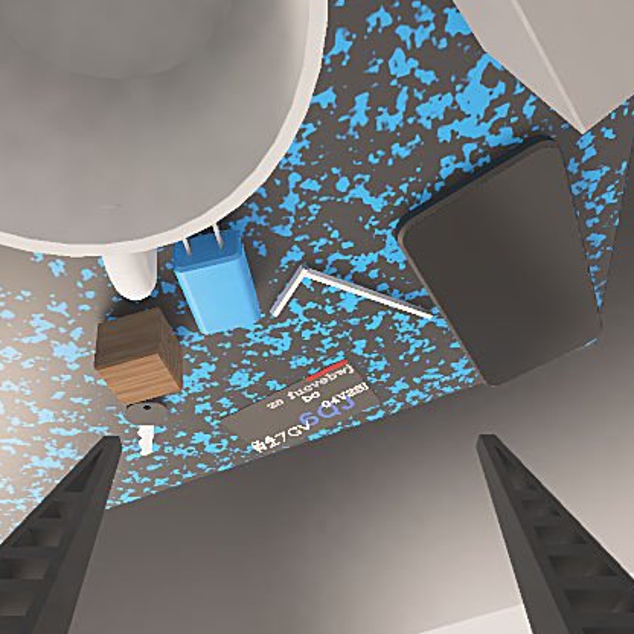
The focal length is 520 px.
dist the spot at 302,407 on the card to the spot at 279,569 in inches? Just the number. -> 95.8
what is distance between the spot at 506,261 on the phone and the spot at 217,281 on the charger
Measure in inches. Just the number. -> 5.4
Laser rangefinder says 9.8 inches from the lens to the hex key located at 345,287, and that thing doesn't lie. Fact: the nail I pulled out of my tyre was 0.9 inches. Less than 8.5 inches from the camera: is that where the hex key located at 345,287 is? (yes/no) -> no
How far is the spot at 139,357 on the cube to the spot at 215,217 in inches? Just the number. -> 5.1
